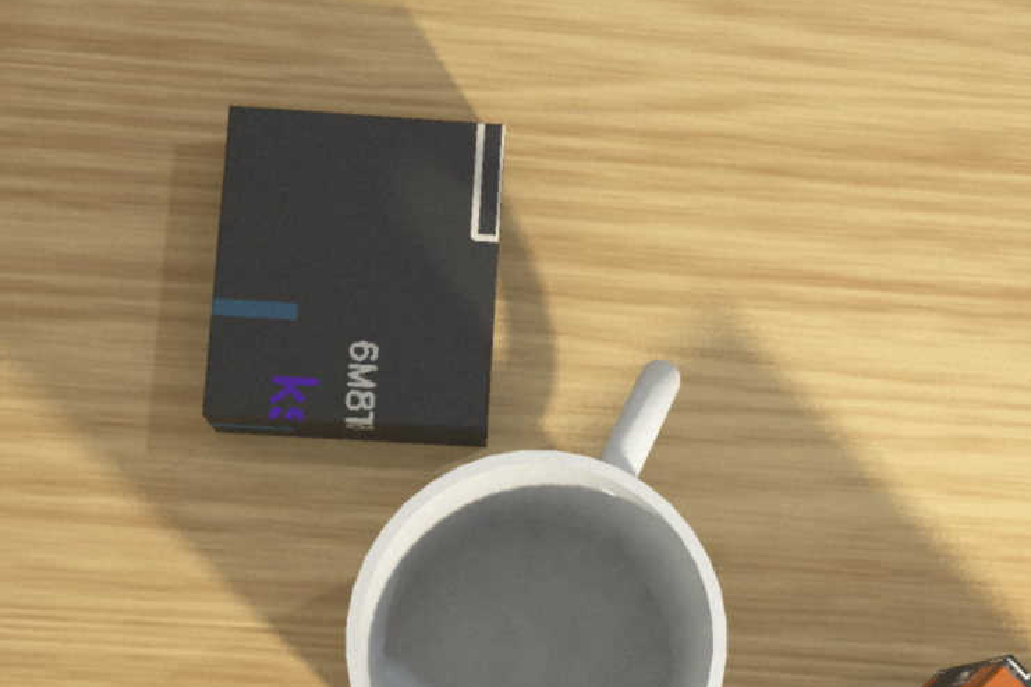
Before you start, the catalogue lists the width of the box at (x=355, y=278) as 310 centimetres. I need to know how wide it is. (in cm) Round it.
310 centimetres can't be right. It looks like about 7 centimetres.

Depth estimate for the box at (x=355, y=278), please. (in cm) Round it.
52 centimetres

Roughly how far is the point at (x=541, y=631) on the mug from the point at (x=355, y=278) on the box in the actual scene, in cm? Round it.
11 centimetres

